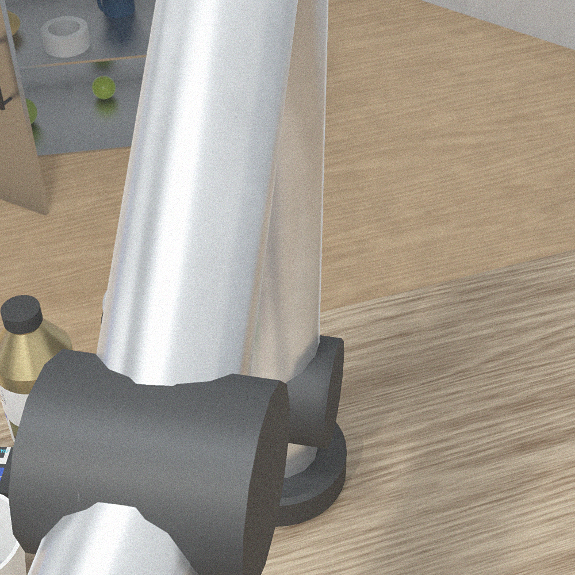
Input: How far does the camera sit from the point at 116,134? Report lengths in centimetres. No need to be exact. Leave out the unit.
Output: 287
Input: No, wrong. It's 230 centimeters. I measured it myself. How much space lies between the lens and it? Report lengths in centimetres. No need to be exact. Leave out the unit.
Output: 230
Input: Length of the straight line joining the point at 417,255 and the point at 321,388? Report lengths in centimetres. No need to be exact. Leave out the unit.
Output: 139
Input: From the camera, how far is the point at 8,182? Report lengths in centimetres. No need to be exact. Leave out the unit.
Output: 210
